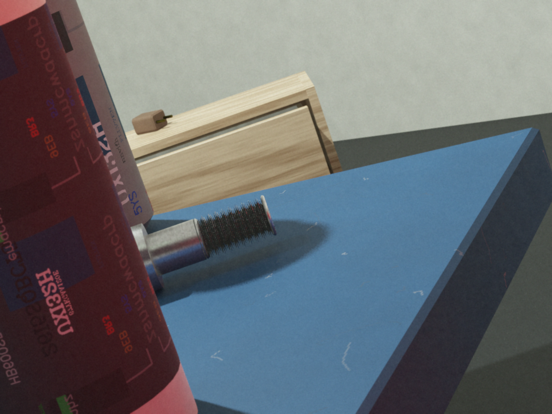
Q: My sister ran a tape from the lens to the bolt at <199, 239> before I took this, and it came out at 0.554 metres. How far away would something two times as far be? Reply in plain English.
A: That would be 1.108 metres.
